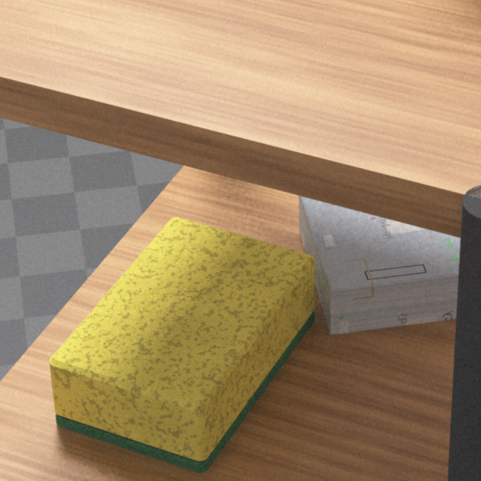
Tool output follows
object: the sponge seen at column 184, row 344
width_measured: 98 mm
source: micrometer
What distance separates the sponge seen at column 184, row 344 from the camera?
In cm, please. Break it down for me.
True size = 9.8 cm (your figure)
Edge pixels: (111, 288), (260, 395)
Size in pixels = sqrt((260 - 111)^2 + (395 - 288)^2) = 183 px
Focal length: about 1940 px
Depth = focal length * true size / size in pixels = 1940 * 9.8 / 183 = 103.9 cm
